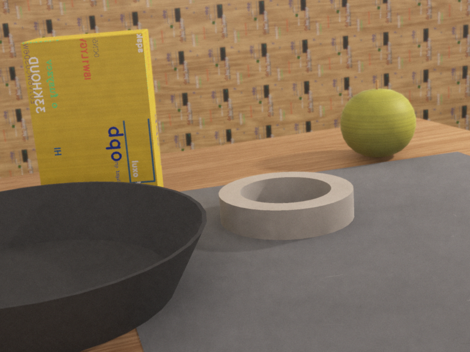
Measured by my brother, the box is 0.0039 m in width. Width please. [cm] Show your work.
0.0039 m can't be right, so I'll go by the picture.
Depth ~ 59.2 cm
Edge pixels: (31, 119), (155, 107)
Size in pixels = sqrt((155 - 31)**2 + (119 - 107)**2) = 125 px
Focal length ~ 690 px
True size = depth * size in pixels / focal length = 59.2 * 125 / 690 = 10.7 cm
